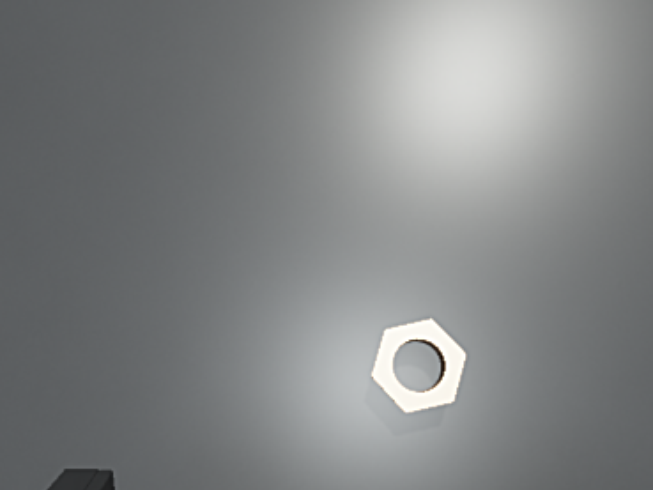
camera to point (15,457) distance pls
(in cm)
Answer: 15cm.
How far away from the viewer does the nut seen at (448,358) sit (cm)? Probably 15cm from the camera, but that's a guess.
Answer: 13.8cm.
